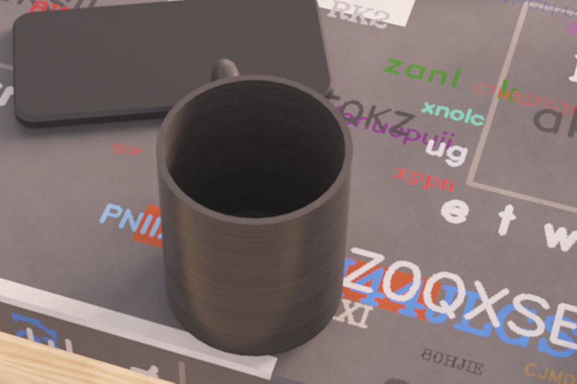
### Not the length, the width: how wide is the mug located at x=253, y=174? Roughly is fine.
8 cm.

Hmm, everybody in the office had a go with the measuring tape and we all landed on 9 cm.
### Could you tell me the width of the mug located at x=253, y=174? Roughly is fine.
9 cm.

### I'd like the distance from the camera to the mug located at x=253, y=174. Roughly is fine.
84 cm.

